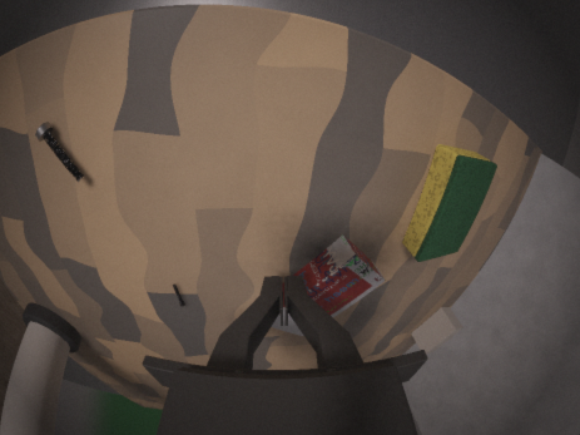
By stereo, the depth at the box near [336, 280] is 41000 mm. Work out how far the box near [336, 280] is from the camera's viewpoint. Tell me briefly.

I think there's been a mix-up: it looks like 157 mm, not 41000 mm.

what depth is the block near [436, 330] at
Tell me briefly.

321 mm or so.

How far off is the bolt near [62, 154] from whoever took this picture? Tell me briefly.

Depth: 79 mm.

